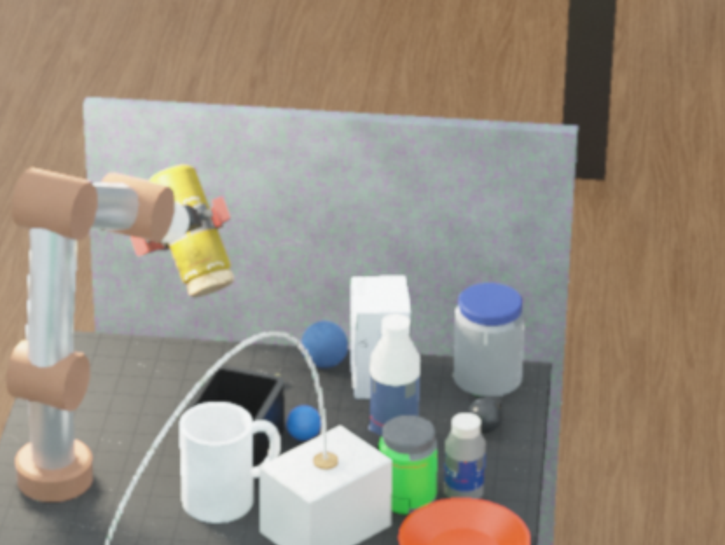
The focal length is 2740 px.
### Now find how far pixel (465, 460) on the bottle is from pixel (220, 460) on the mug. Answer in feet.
0.9

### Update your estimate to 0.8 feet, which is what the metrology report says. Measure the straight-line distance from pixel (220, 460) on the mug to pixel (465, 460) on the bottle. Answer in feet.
0.8

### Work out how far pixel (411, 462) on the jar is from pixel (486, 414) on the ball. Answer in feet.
0.5

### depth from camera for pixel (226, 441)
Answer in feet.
9

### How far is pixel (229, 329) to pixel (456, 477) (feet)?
2.3

